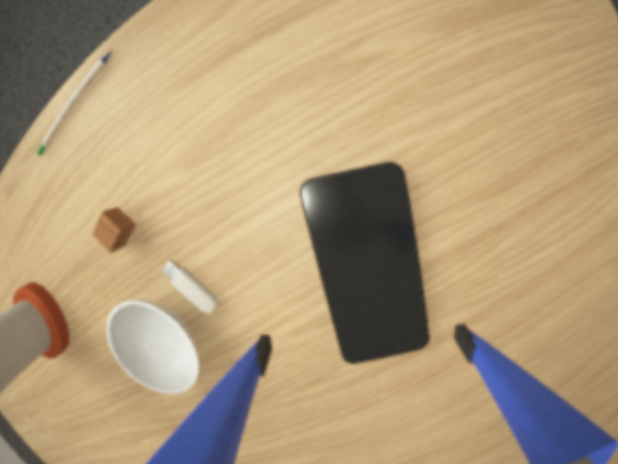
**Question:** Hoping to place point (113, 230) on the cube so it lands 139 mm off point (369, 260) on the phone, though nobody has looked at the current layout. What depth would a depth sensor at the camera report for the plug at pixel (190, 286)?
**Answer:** 240 mm

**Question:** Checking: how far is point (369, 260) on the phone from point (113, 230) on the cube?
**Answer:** 196 mm

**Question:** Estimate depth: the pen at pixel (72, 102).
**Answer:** 217 mm

